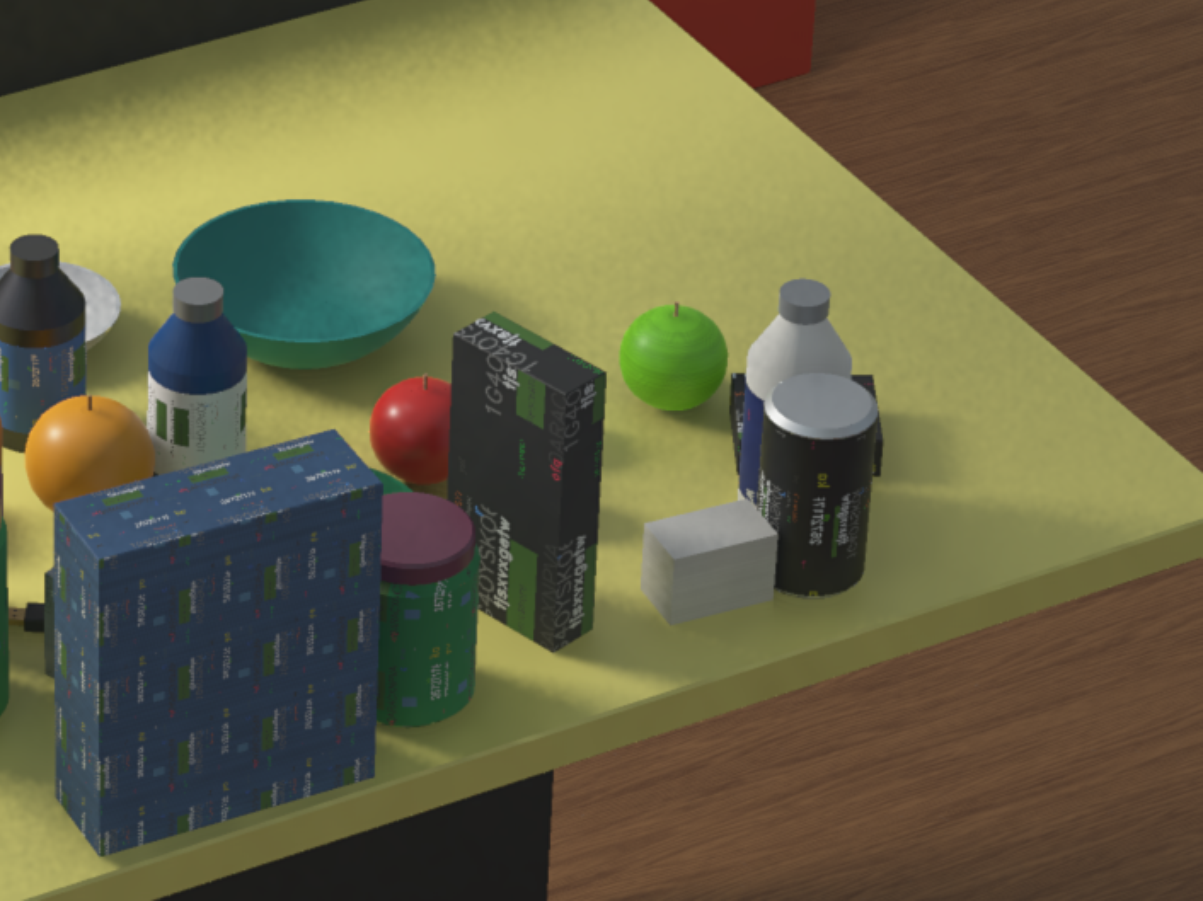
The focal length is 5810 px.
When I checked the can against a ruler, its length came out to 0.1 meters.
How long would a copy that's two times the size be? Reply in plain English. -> That would be 0.2 meters.
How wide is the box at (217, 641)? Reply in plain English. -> The box at (217, 641) has a width of 0.14 meters.
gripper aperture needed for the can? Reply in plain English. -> The width across the can works out to 0.05 meters.
